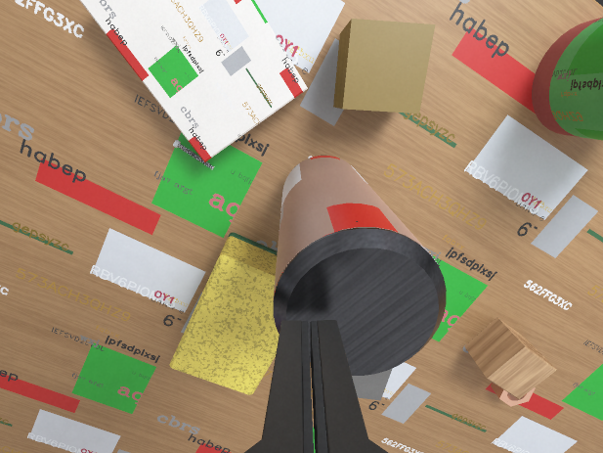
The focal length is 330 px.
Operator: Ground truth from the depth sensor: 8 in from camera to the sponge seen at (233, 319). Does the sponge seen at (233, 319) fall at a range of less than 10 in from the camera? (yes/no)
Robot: Yes
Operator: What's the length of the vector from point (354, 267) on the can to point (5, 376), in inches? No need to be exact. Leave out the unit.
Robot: 13
